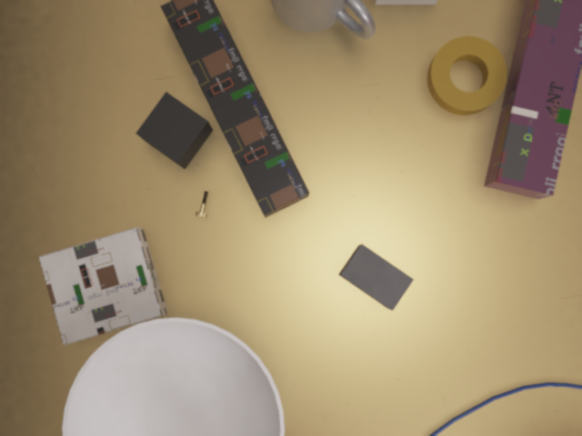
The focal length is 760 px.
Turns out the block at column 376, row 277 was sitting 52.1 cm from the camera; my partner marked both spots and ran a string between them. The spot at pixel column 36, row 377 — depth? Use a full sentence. The z-distance from the camera to the spot at pixel column 36, row 377 is 54.6 cm.
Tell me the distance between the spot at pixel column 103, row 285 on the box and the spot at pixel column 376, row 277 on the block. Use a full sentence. In the real scene, the spot at pixel column 103, row 285 on the box and the spot at pixel column 376, row 277 on the block are separated by 18.8 cm, point to point.
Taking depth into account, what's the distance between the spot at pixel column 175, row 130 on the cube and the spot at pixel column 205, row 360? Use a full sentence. The direct distance between the spot at pixel column 175, row 130 on the cube and the spot at pixel column 205, row 360 works out to 16.3 cm.
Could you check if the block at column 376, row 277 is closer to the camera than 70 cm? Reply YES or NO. YES
